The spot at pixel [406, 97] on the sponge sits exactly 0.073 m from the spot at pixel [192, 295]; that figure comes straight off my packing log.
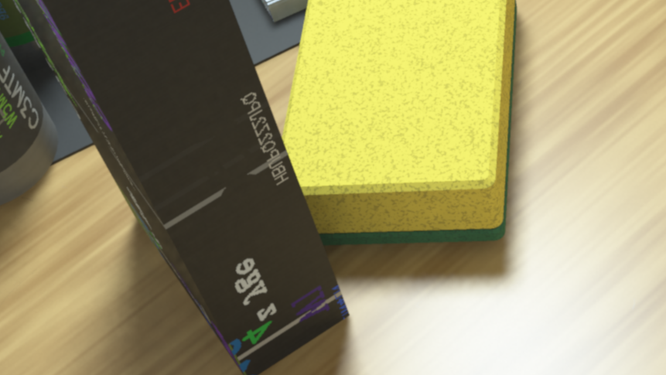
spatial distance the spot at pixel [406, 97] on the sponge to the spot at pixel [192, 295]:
0.073 m
